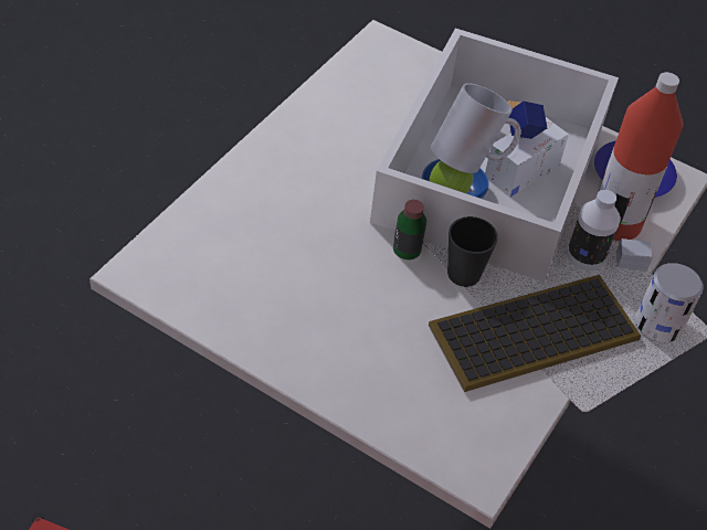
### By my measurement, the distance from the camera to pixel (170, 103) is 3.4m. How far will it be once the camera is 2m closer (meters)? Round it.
1.4m

